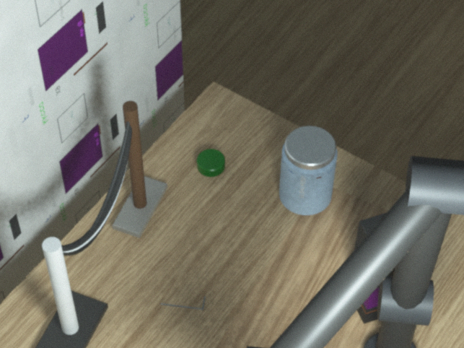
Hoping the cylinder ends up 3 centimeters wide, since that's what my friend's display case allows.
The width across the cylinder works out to 5 centimeters.
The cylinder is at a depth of 189 centimeters.
